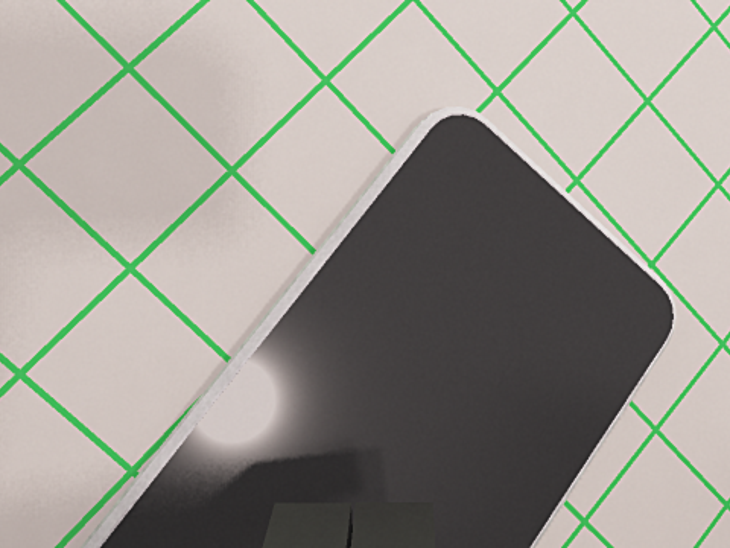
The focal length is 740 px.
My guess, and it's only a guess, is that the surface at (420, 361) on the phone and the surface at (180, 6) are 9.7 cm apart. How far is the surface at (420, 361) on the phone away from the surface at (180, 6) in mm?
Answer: 83 millimetres.
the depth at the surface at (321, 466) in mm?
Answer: 140 millimetres.
